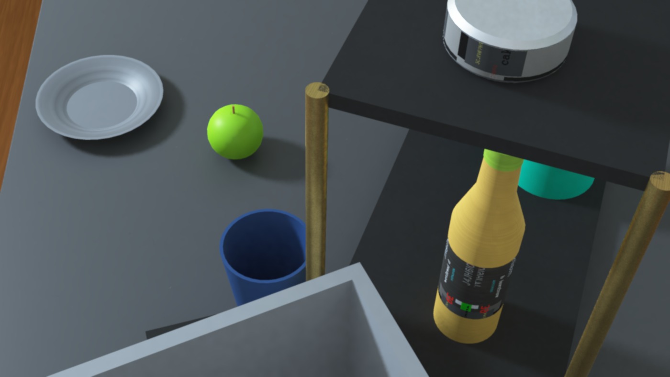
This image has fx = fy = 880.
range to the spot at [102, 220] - 35 inches.
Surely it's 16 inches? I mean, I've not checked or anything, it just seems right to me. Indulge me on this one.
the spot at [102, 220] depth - 35 inches.
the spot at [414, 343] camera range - 31 inches.
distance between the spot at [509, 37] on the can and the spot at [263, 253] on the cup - 14 inches.
